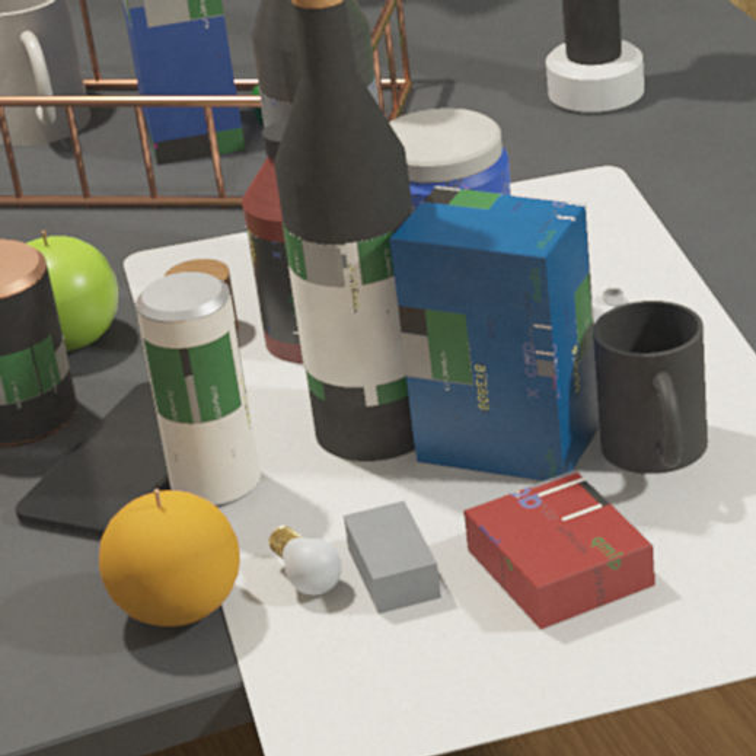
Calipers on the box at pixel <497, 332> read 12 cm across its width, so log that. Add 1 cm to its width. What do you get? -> 13 cm.
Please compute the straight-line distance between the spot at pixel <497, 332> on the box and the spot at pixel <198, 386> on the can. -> Roughly 19 cm.
